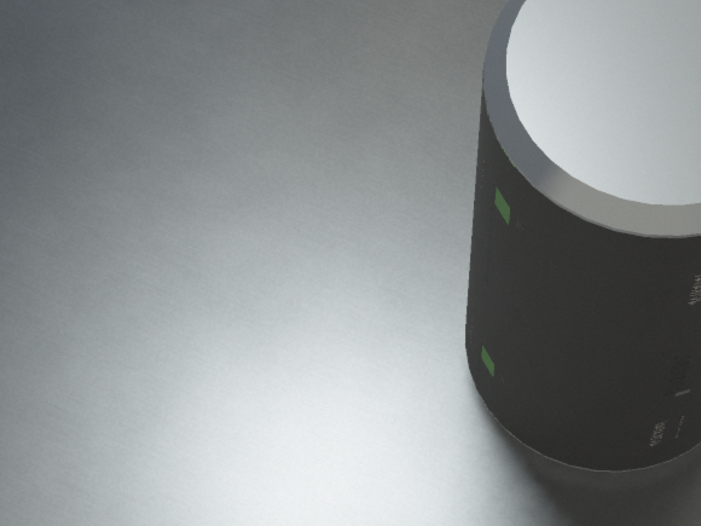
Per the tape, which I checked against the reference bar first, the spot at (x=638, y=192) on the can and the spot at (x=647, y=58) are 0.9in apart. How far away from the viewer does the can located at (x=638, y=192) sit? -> about 12.2in
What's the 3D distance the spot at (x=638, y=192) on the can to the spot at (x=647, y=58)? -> 0.9in
